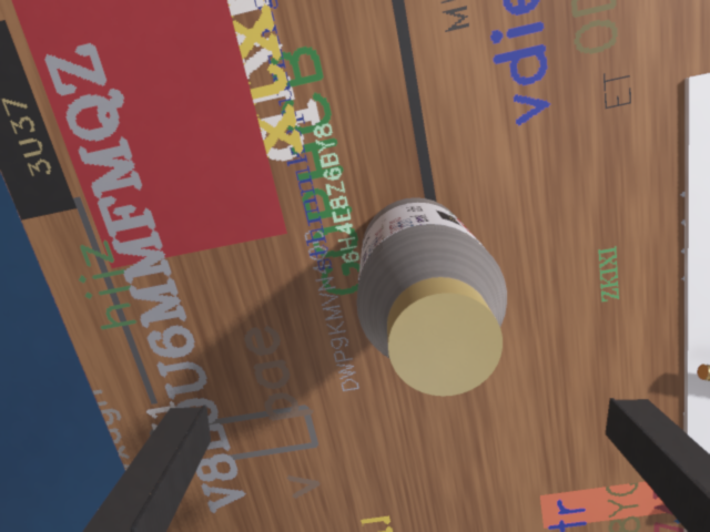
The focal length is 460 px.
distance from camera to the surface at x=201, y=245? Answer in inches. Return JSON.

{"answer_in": 8.8}

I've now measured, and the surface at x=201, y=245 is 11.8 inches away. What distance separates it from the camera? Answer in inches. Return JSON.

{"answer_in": 11.8}

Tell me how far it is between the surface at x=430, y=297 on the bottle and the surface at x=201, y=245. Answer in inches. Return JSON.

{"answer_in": 7.5}

